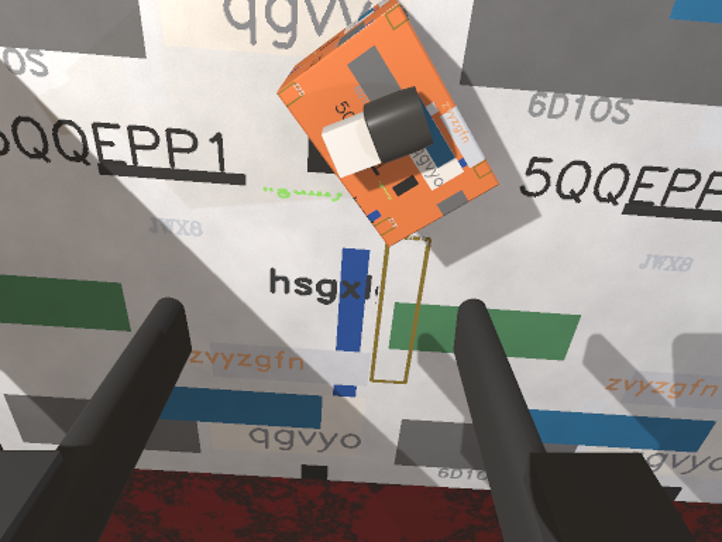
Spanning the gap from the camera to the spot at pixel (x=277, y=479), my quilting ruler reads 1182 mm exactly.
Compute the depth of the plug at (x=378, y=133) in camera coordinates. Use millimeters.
approx. 124 millimeters
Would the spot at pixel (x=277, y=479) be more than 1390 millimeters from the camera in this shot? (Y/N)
N
